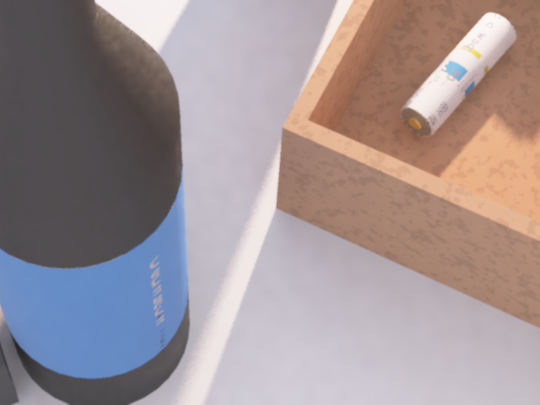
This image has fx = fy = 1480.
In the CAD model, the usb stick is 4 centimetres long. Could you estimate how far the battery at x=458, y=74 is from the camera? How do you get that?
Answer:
True size ≈ 6.8 cm
Endpoints: (410, 128), (506, 21)
Apparent size = √((506 − 410)² + (128 − 21)²) = 144 px
Distance = focal length × true size / apparent size = 1480 × 6.8 / 144 = 69.9 cm
